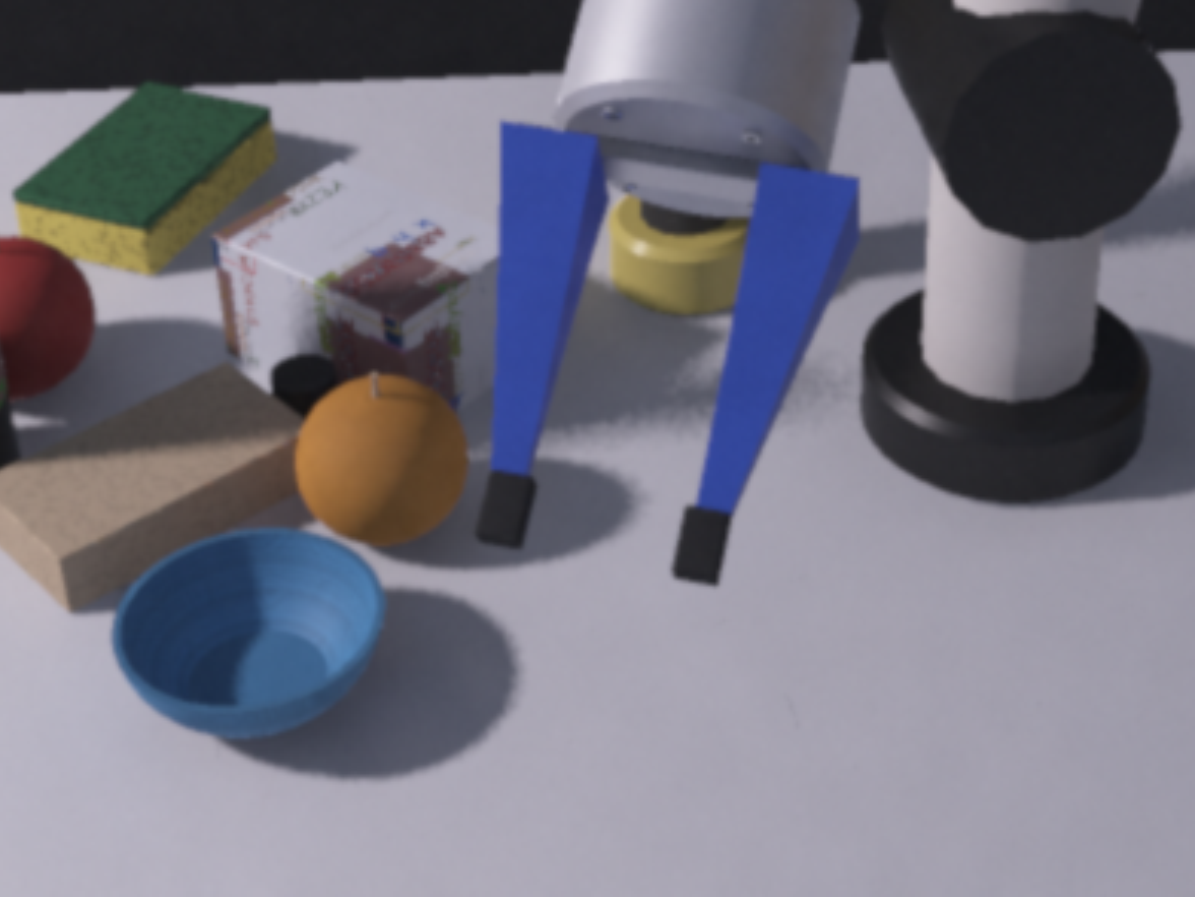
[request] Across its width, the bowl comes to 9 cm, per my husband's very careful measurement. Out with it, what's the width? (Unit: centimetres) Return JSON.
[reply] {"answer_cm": 9}
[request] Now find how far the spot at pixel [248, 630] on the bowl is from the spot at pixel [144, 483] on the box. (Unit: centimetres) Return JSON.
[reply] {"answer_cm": 7.5}
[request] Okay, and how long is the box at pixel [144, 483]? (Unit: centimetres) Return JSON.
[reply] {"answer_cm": 11.7}
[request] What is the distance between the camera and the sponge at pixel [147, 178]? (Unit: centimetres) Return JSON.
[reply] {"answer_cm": 103.7}
